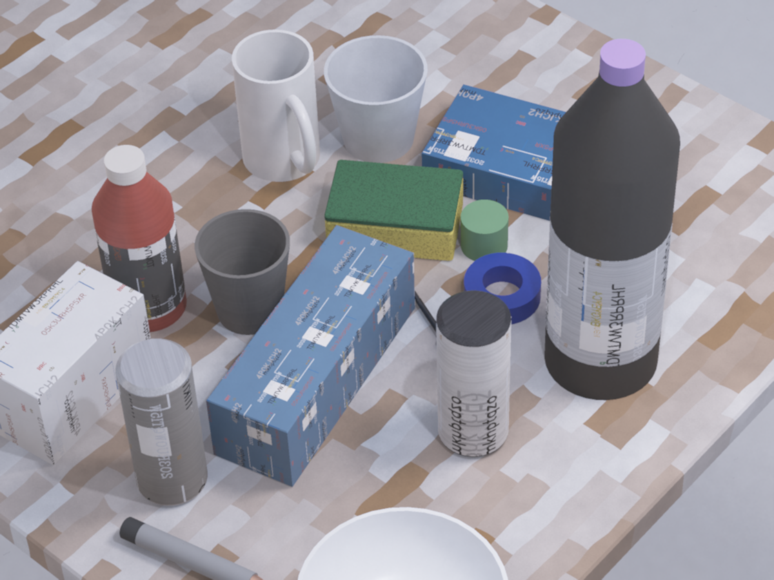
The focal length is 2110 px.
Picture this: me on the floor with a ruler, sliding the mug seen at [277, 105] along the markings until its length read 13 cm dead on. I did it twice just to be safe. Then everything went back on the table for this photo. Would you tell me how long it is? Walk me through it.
Physical span ≈ 13.0 cm (as stated)
So the length is 13.0 cm.
